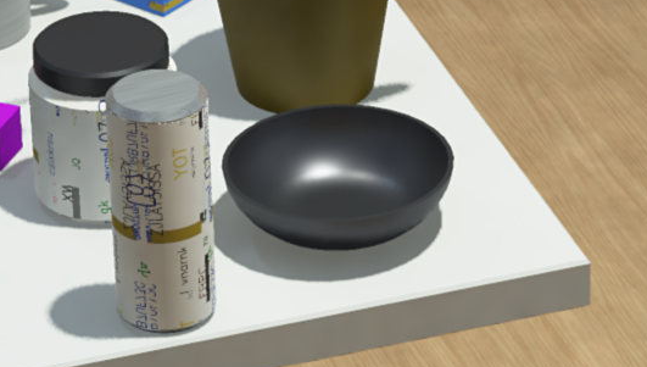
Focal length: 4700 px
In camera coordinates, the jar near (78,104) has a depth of 2.53 m.
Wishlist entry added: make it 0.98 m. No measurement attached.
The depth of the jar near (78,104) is 2.53 m.
